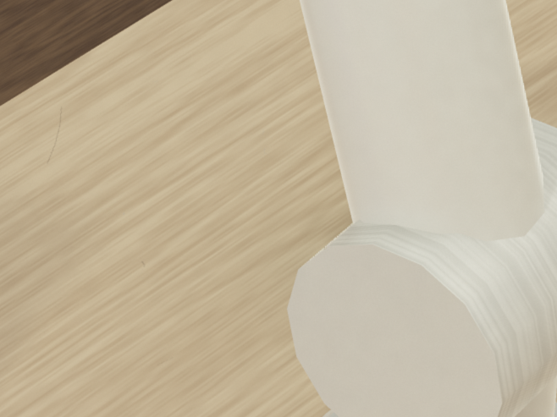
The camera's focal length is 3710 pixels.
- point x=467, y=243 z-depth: 40.4 in
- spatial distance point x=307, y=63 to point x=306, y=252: 4.4 in
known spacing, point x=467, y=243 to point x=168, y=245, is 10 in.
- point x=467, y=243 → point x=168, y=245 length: 10 in
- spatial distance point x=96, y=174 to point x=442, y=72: 12.4 in
